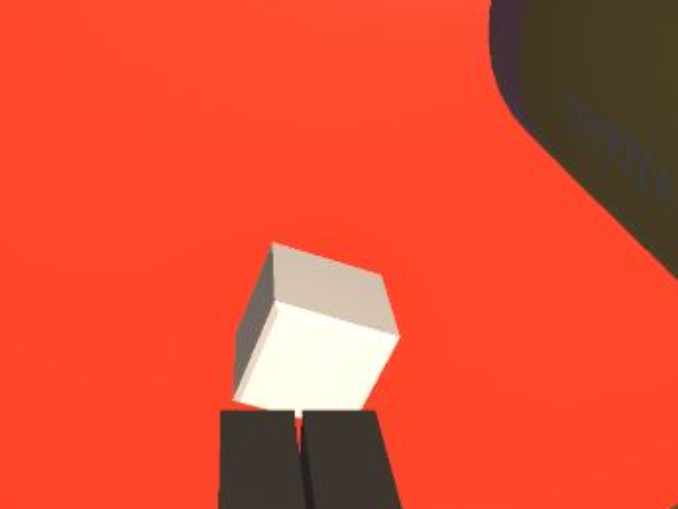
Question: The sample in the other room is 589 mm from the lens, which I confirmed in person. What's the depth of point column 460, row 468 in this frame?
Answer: 161 mm

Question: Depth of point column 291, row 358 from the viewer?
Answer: 114 mm

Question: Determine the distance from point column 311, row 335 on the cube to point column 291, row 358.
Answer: 6 mm

